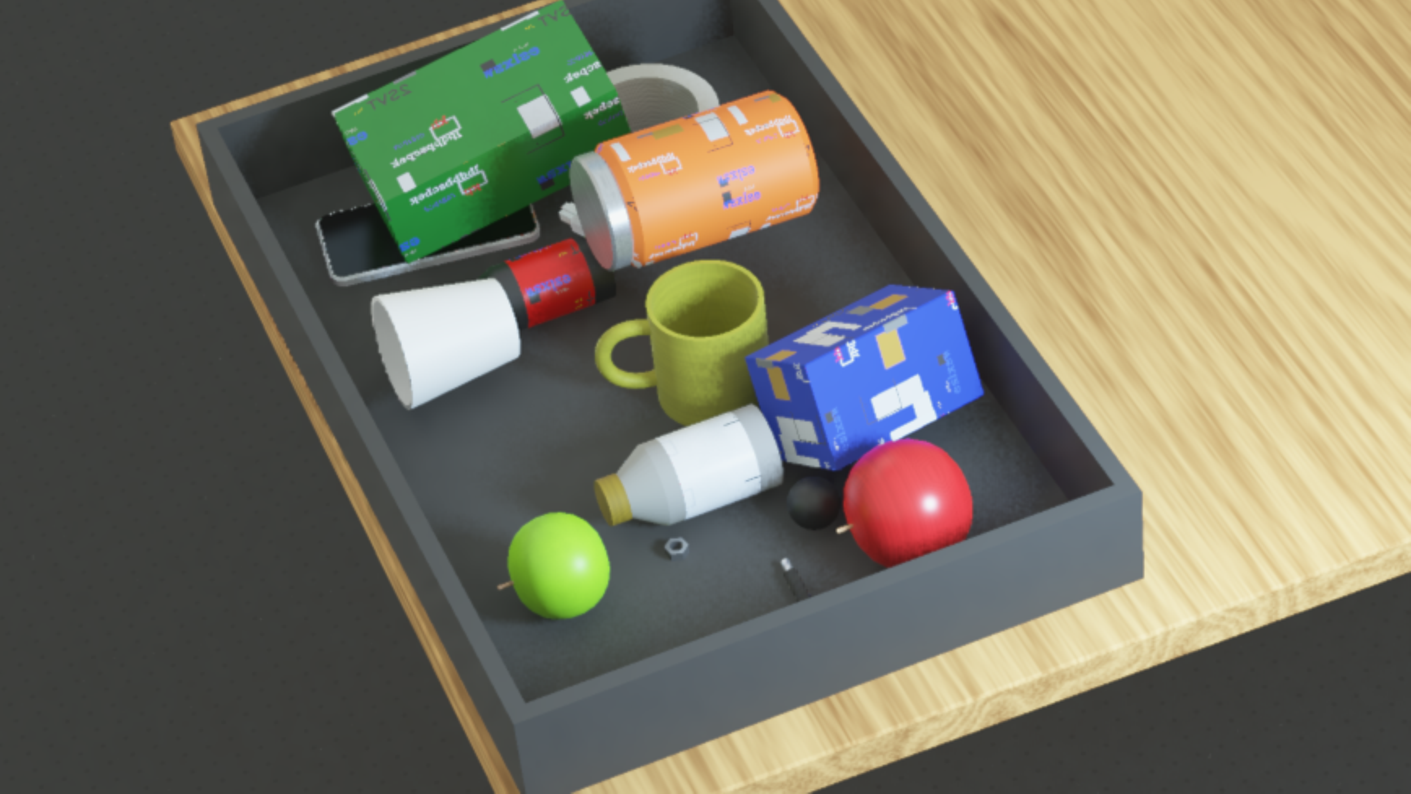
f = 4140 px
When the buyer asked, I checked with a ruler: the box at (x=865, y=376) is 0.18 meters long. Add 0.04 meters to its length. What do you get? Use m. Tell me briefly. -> That would be 0.22 meters.
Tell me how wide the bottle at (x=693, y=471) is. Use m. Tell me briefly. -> The bottle at (x=693, y=471) has a width of 0.07 meters.
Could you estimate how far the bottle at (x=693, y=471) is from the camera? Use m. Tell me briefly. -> The range from the camera to the bottle at (x=693, y=471) is 3.4 meters.
